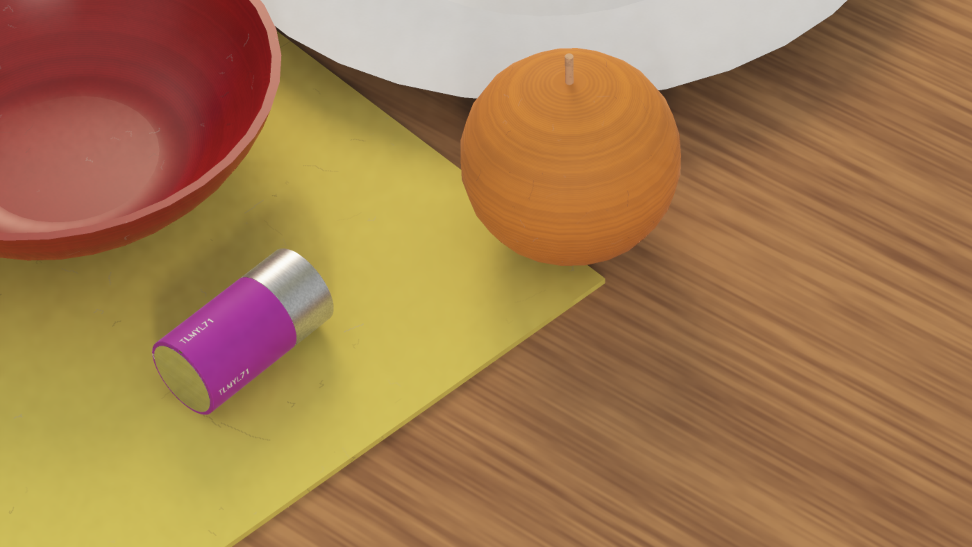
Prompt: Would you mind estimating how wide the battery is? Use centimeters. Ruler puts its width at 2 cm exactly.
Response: 2 cm

